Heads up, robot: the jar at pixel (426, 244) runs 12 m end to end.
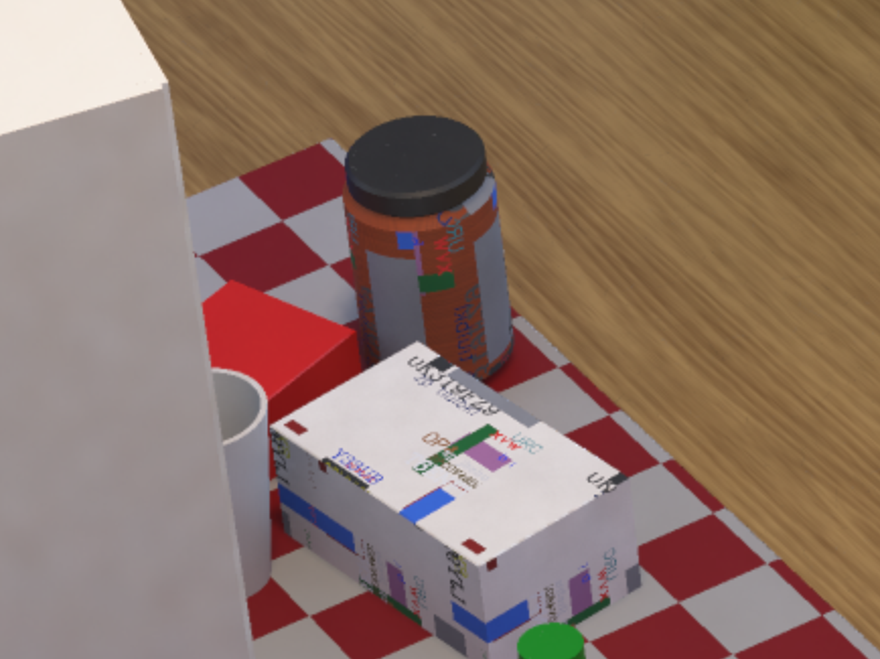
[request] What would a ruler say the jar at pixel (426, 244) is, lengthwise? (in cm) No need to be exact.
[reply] I think there's been a mix-up: it looks like 12 centimetres, not 12 m.
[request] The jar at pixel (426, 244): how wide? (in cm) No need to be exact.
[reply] 7 centimetres
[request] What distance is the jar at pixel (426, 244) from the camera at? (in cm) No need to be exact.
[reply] 370 centimetres
